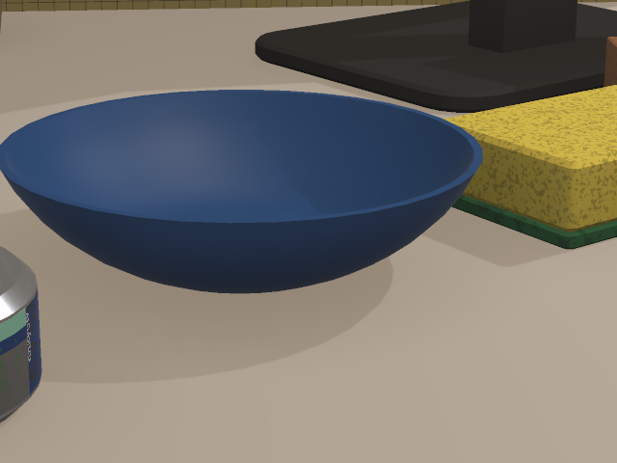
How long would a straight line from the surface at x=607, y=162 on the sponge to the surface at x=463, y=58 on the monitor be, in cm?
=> 25.5 cm
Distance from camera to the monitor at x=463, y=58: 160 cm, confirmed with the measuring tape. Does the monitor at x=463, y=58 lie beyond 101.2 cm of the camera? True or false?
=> true
